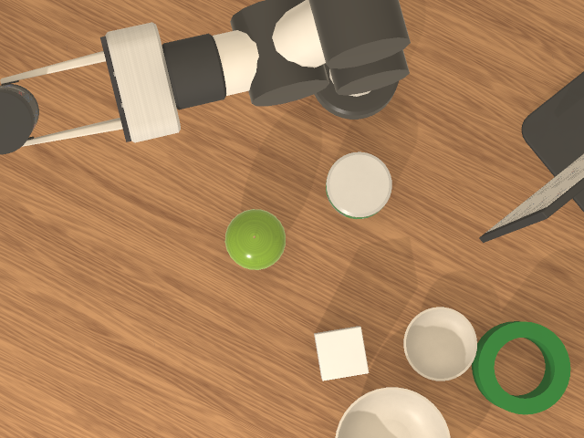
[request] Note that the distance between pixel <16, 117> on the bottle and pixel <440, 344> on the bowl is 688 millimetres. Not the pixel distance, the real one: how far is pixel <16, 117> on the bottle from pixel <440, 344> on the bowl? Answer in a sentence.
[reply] Pixel <16, 117> on the bottle and pixel <440, 344> on the bowl are 688 millimetres apart.
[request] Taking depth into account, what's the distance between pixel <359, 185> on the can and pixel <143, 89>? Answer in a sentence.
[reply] Going straight from pixel <359, 185> on the can to pixel <143, 89> covers 375 millimetres.
